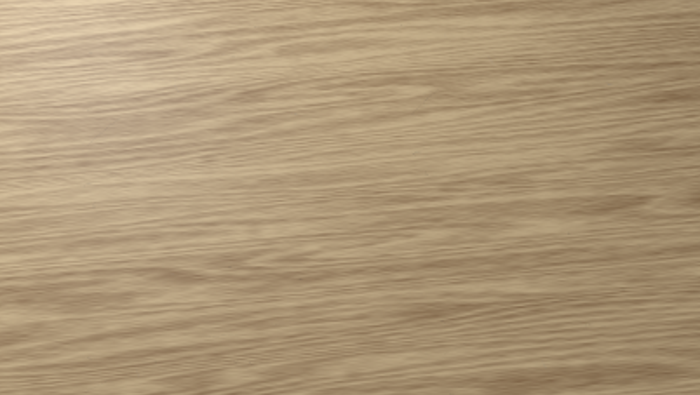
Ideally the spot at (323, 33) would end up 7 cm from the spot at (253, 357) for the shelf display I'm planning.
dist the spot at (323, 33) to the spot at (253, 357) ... 17 cm
